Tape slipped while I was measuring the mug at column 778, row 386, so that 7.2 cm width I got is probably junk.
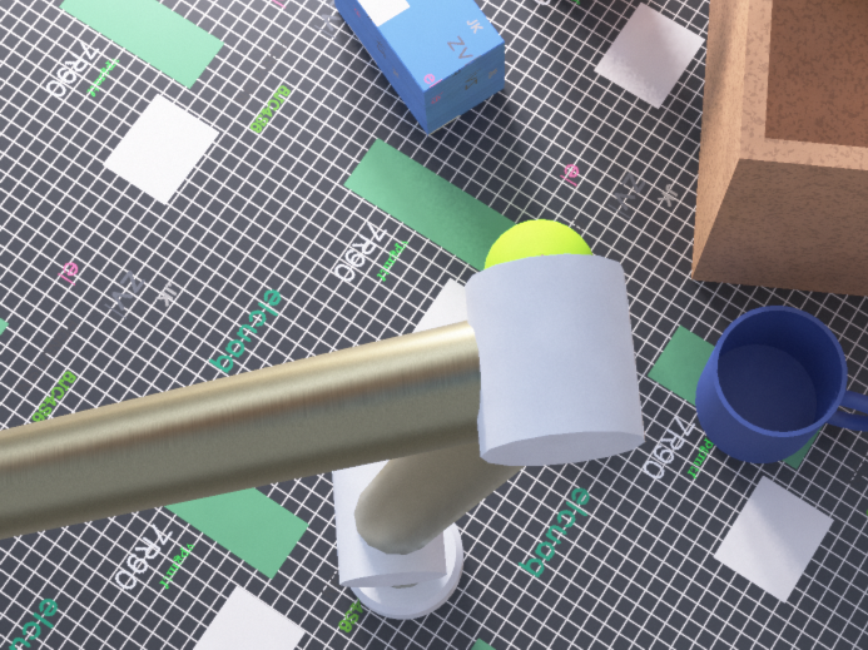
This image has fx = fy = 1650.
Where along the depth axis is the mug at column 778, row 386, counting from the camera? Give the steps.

Actual size ≈ 9.9 cm
Opposite edges: (695, 405), (844, 361)
Size in the image = √((844 - 695)² + (405 - 361)²) = 155 px
Depth = focal length · actual size / size in the image = 1650 · 9.9 / 155 = 105.4 cm
